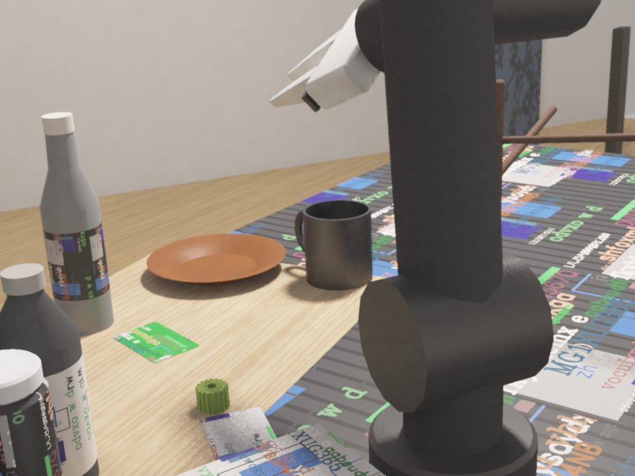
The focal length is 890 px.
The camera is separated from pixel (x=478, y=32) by 0.572 metres.
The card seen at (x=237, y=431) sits 0.753 metres from the camera.
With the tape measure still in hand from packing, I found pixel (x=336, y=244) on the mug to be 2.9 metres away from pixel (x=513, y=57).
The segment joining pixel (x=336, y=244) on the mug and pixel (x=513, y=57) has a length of 2.9 metres.
